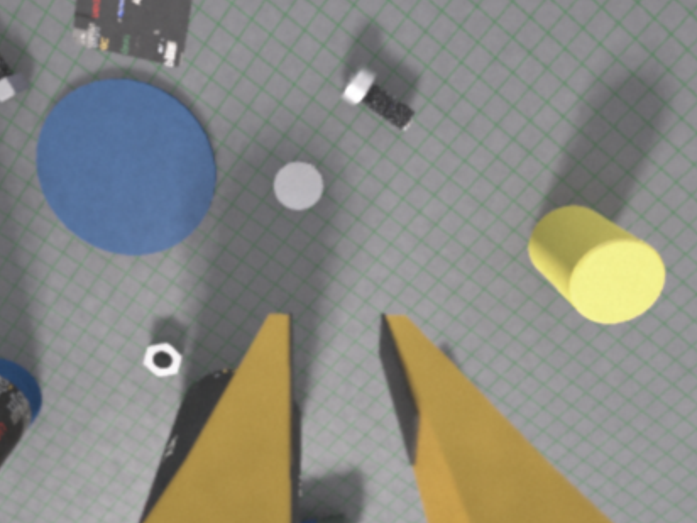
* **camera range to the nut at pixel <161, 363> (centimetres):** 31.7
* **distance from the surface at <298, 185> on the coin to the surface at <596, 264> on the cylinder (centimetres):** 14.2
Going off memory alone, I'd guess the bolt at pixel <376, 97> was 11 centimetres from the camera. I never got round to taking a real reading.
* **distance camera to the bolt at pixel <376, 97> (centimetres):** 26.1
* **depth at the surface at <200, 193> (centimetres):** 28.2
